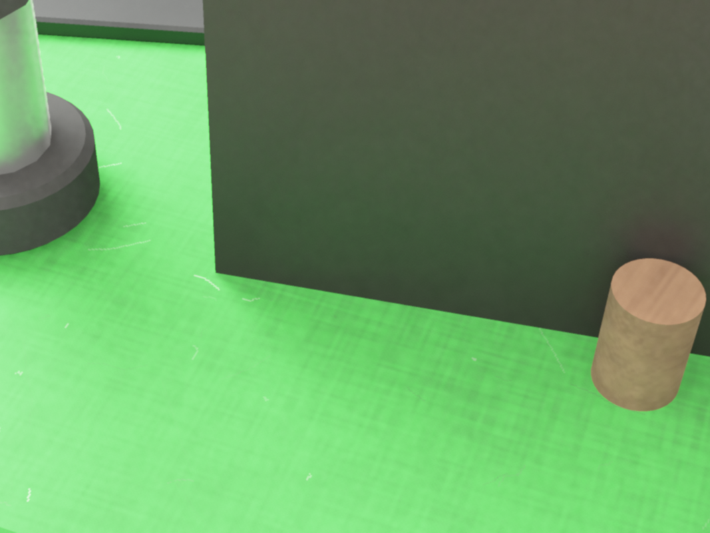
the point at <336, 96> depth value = 54.3 cm.
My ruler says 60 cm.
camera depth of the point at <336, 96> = 60 cm.
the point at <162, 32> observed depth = 83.2 cm.
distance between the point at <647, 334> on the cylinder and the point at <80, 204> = 30 cm.
